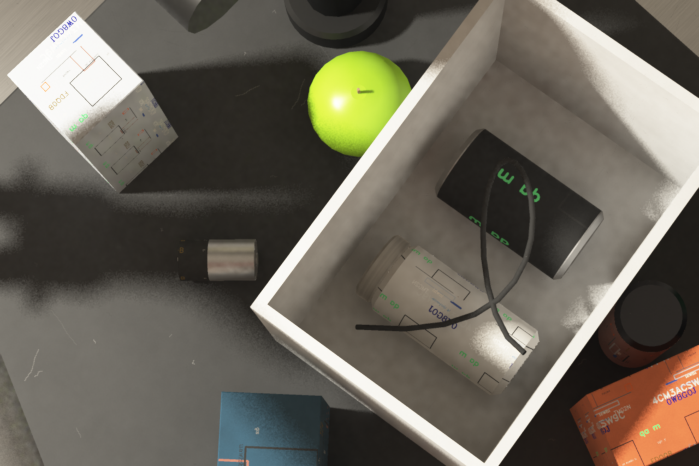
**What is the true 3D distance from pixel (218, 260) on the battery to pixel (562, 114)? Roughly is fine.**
~1 foot

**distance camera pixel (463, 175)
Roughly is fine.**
~5 feet

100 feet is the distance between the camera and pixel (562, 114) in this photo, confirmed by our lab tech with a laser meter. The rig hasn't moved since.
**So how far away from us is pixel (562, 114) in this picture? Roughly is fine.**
It looks closer to 5 feet, so I'd double-check that 100 feet.

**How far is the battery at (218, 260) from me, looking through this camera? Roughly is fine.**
~5 feet

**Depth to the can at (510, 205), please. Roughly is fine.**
~5 feet

